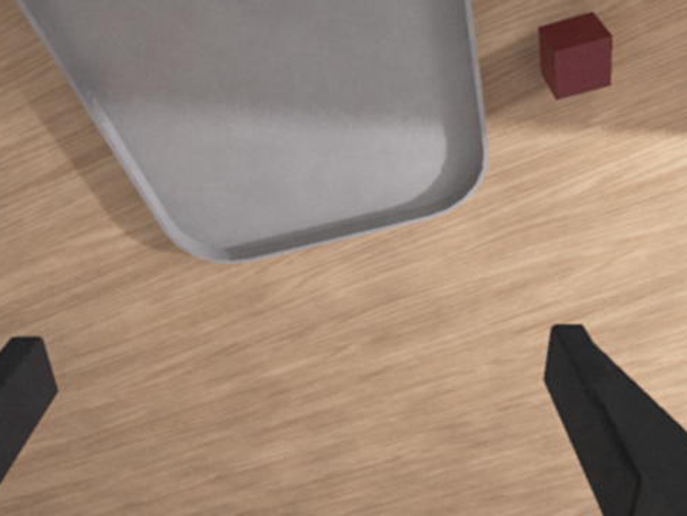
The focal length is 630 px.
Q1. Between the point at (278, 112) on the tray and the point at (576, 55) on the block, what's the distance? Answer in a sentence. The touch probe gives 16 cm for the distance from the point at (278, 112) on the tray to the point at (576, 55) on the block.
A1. The Euclidean distance from the point at (278, 112) on the tray to the point at (576, 55) on the block measures 16 cm.

